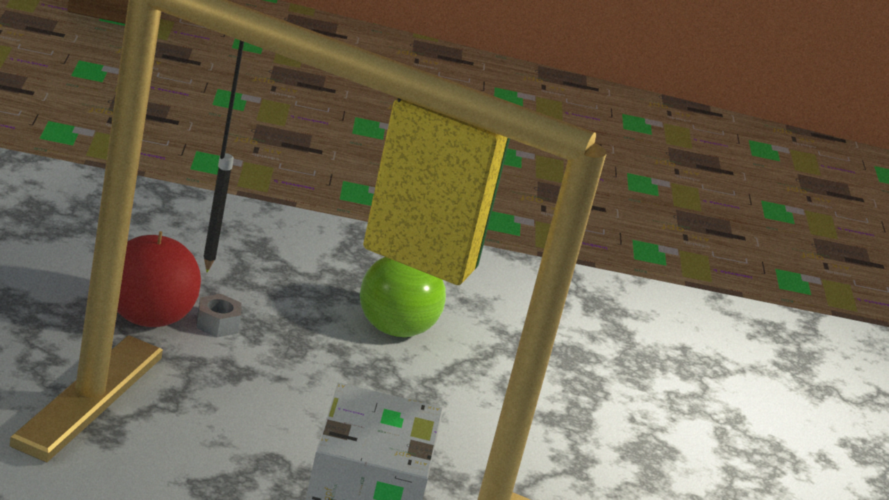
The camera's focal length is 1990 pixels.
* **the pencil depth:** 1.3 m
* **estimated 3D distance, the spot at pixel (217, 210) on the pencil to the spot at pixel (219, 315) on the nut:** 0.2 m
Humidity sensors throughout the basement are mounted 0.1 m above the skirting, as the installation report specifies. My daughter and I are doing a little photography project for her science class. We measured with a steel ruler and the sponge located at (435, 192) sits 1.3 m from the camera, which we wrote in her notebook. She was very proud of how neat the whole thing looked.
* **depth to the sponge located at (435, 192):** 1.3 m
